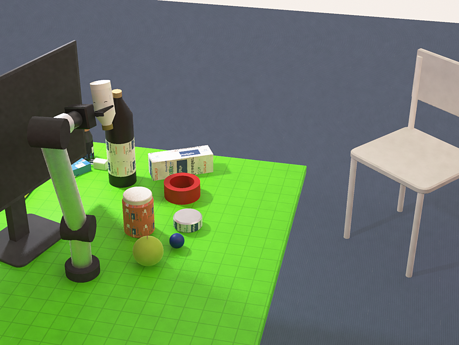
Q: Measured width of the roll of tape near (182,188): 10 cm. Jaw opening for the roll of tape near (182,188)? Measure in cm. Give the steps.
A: Real size: about 10.0 cm (from the question)
Answer: 10.0 cm
